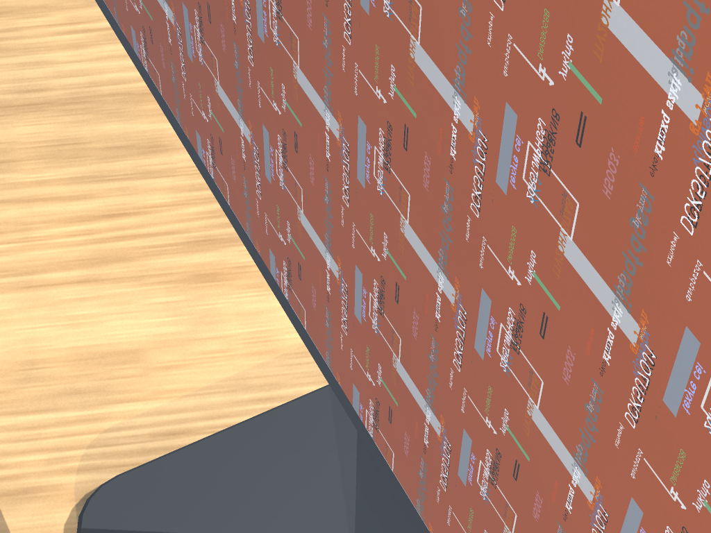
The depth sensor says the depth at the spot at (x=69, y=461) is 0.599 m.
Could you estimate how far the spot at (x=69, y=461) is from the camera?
0.599 m
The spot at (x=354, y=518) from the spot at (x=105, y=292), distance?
0.157 m
